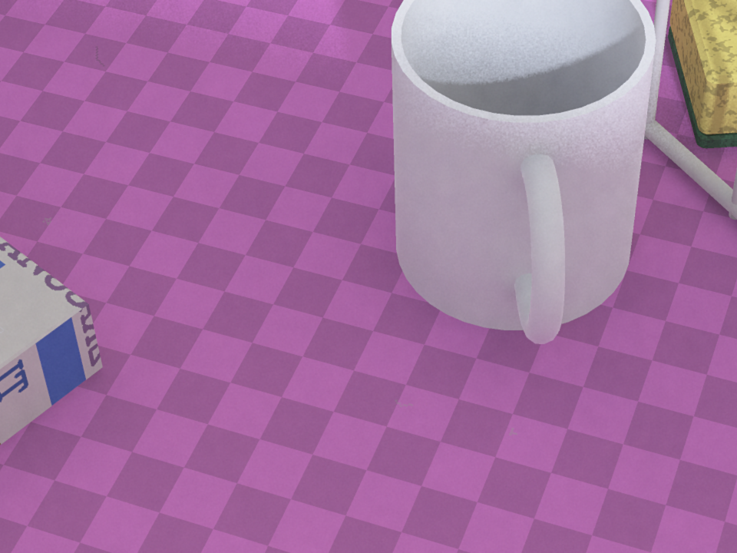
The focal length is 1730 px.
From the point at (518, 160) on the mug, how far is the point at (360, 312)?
approx. 9.2 cm

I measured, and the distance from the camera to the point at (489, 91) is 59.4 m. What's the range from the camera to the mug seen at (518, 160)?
approx. 51.2 cm

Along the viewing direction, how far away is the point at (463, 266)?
approx. 55.3 cm

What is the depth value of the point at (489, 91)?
That 59.4 m doesn't fit this picture. I'd estimate 59.4 cm.

